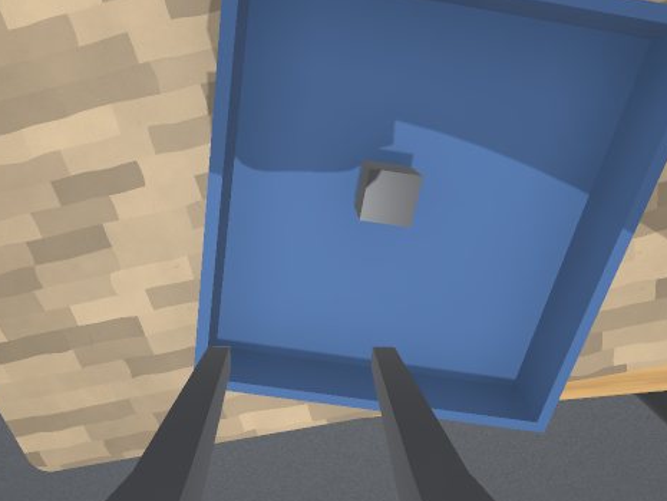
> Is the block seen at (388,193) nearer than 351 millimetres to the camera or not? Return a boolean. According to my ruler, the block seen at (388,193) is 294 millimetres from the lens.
True
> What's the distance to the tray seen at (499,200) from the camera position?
Depth: 338 millimetres.
